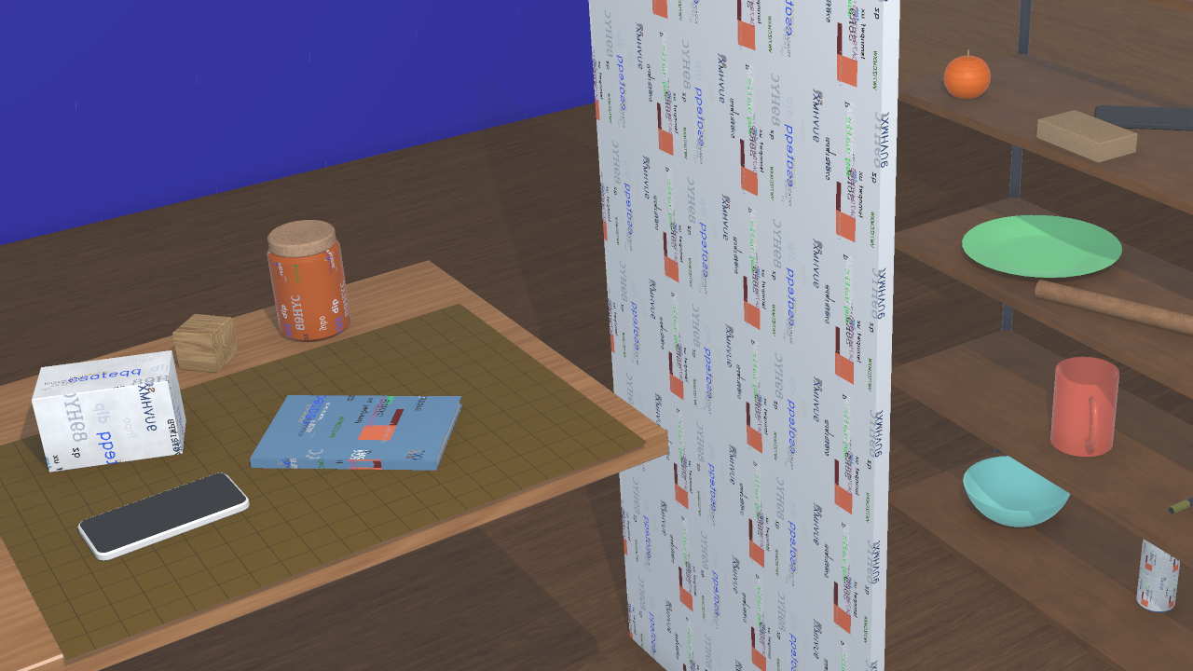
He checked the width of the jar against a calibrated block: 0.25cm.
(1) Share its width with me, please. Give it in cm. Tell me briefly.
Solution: That 0.25cm doesn't fit this picture. I'd estimate 8cm.
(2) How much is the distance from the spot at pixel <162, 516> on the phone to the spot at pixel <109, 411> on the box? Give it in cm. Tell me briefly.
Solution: I'd say 14cm.
